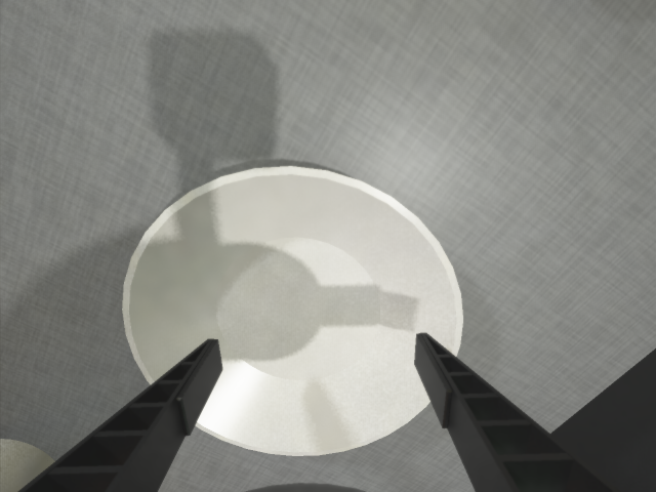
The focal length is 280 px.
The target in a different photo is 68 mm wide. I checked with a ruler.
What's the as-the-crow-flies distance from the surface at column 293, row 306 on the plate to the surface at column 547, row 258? about 134 mm
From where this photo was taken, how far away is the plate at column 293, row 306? about 149 mm
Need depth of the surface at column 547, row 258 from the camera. about 143 mm
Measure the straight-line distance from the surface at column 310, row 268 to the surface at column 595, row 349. about 172 mm
